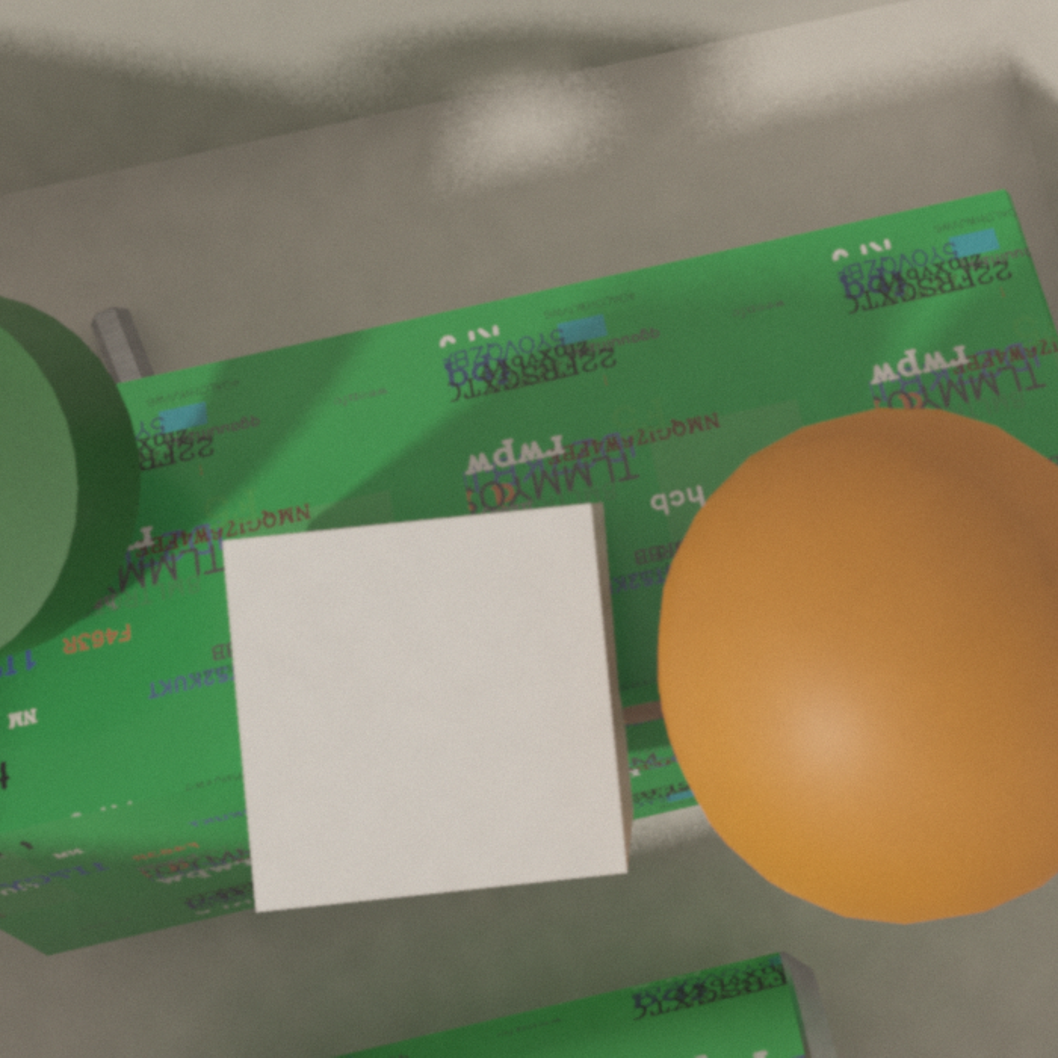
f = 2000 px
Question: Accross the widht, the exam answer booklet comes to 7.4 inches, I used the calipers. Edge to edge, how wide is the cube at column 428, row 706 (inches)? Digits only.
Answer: 2

